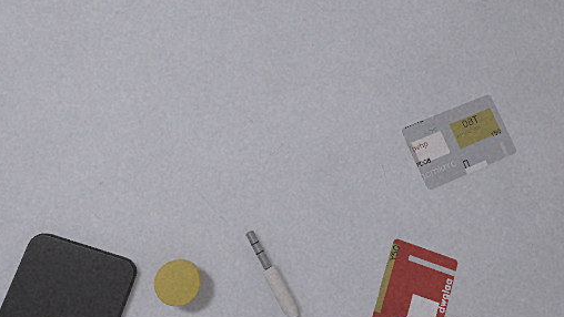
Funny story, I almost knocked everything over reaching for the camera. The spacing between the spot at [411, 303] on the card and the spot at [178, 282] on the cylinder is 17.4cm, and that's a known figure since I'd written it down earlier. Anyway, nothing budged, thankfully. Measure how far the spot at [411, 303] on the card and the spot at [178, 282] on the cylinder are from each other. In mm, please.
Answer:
174 mm
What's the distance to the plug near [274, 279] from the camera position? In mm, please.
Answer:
340 mm
